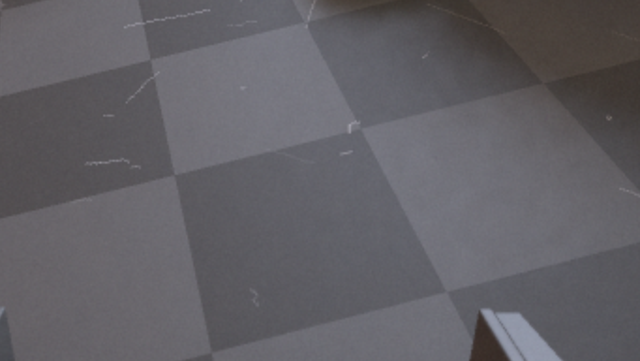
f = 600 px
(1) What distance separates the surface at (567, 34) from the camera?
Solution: 18.7 cm
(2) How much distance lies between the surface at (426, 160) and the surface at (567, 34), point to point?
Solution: 6.5 cm
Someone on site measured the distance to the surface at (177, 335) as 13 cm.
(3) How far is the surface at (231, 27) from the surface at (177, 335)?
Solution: 11.2 cm
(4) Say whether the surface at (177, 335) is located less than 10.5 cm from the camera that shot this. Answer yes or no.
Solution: no
